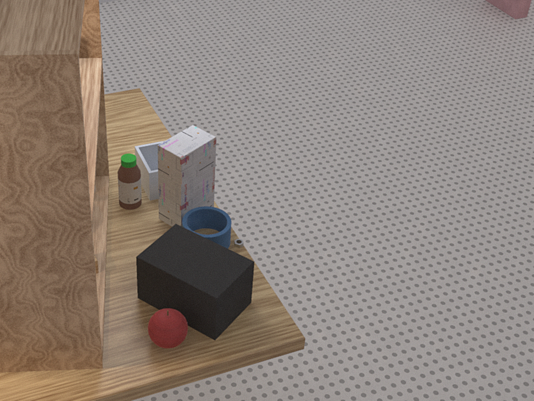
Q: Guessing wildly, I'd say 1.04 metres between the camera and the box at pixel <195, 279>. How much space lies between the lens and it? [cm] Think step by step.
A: Actual size ≈ 20.0 cm
Edge pixels: (143, 251), (246, 307)
Size in the image = sqrt((246 - 143)^2 + (307 - 251)^2) = 117 px
Focal length ≈ 820 px
Distance = focal length * actual size / size in the image = 820 * 20.0 / 117 = 140.2 cm
